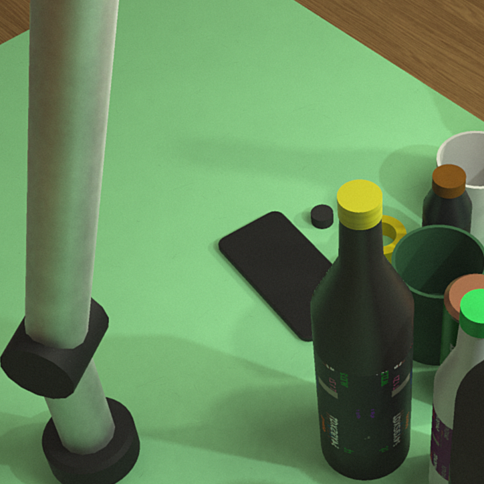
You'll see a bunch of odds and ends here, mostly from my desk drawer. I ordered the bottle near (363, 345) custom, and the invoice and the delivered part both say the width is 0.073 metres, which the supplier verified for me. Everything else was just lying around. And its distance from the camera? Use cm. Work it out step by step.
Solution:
True size ~ 7.3 cm (given)
Edges: (312, 329), (413, 329)
Apparent size = 413 - 312 = 101 px
Focal length ~ 1170 px
Depth = focal length * true size / apparent size = 1170 * 7.3 / 101 = 84.6 cm
